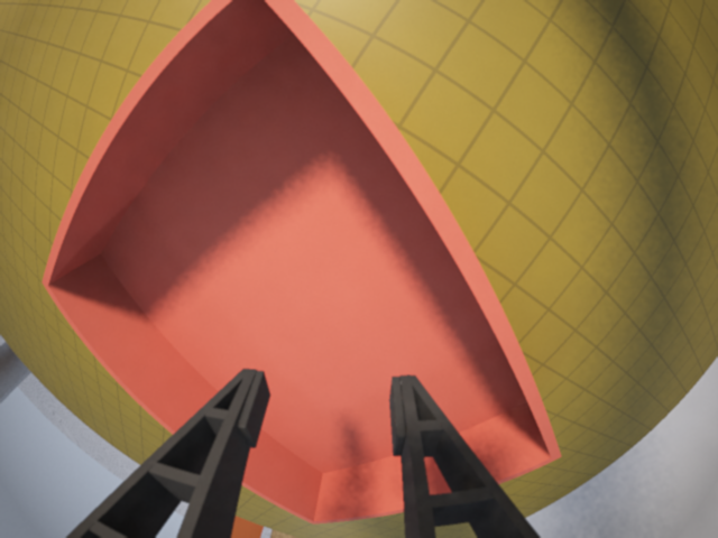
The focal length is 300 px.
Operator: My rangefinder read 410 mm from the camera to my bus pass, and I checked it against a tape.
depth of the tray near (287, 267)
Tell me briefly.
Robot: The tray near (287, 267) sits about 138 mm away.
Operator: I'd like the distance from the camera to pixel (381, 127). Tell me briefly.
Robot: Looks like 68 mm.
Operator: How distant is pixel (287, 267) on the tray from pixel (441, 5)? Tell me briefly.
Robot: It's about 136 mm.
